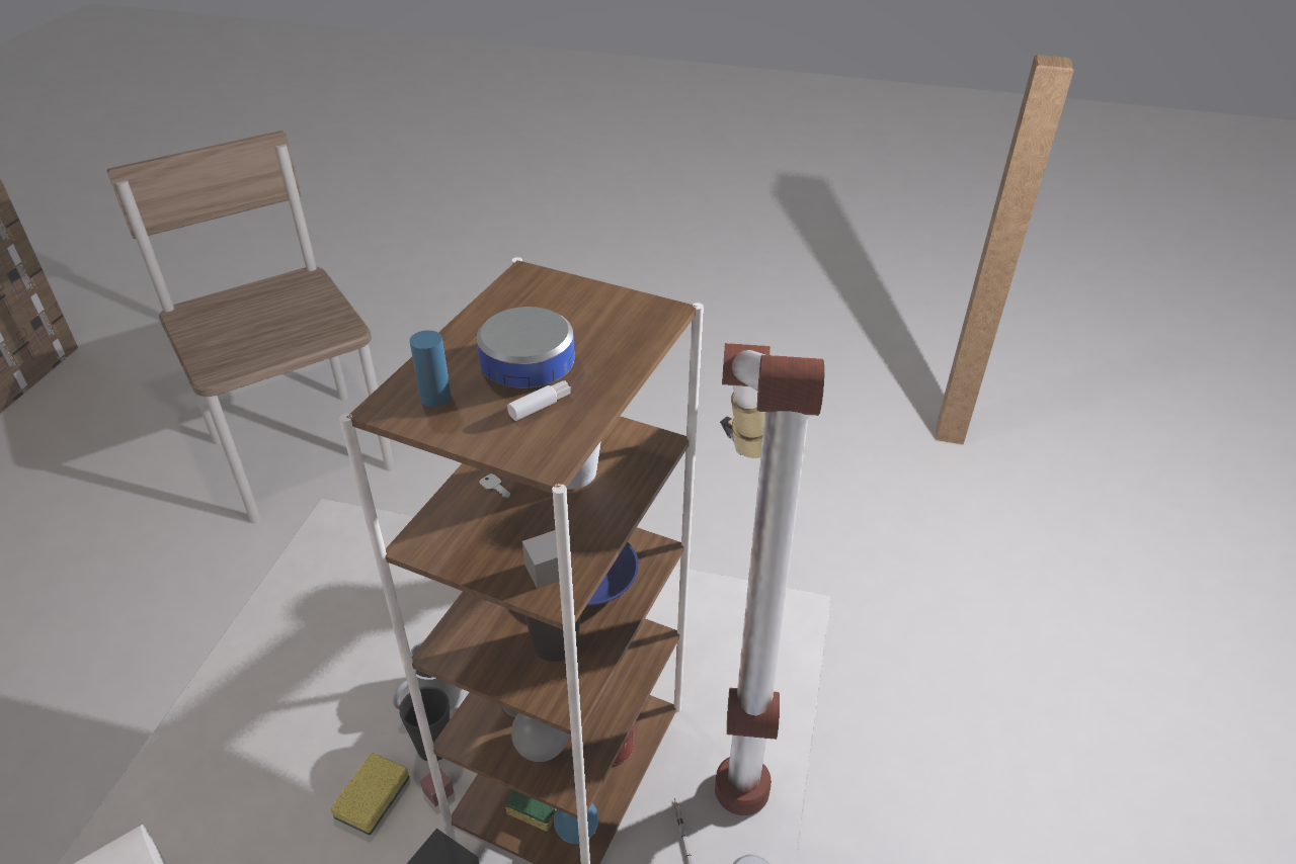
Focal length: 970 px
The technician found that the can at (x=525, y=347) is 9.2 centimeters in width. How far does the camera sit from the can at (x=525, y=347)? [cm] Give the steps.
Actual span ≈ 9.2 cm (as stated)
Edge pixels: (478, 348), (573, 348)
Span in the image = 573 - 478 = 95 px
Depth = focal length * actual span / span in the image = 970 * 9.2 / 95 = 93.9 cm
